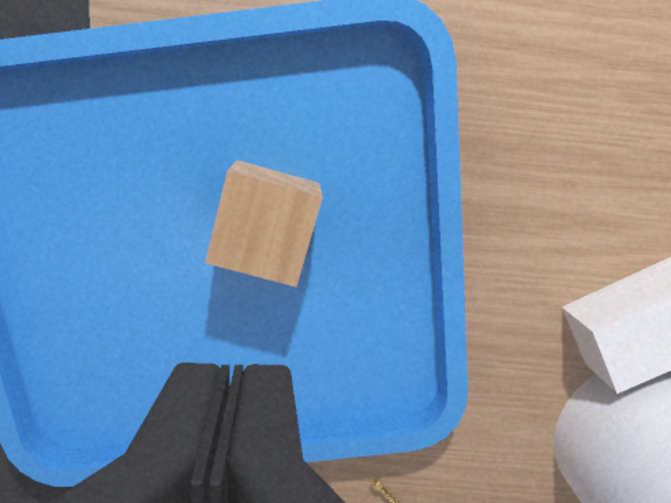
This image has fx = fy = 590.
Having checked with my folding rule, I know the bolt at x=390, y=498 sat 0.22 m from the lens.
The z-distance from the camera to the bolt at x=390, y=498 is 0.22 m.
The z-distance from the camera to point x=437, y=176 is 0.18 m.
